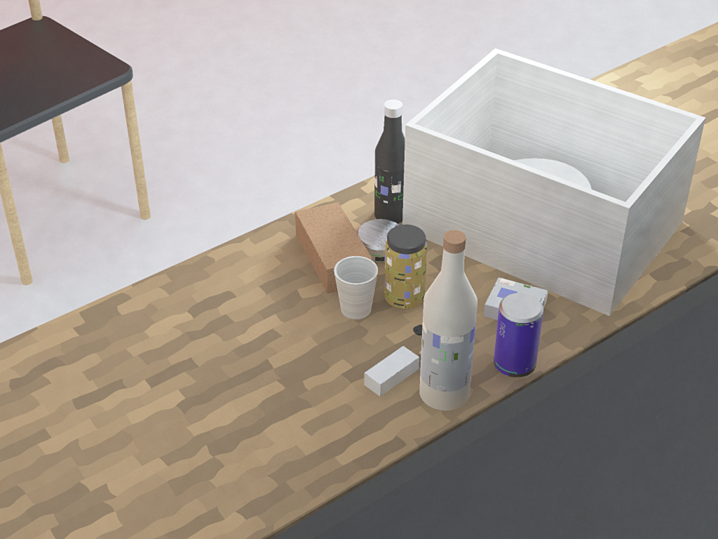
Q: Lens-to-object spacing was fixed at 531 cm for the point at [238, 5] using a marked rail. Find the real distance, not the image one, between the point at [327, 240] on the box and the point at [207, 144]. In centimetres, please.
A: Around 204 cm
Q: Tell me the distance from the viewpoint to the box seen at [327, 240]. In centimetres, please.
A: Around 255 cm
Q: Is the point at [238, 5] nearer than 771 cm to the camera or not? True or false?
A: True
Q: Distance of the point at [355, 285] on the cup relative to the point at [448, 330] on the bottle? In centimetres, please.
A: Around 31 cm
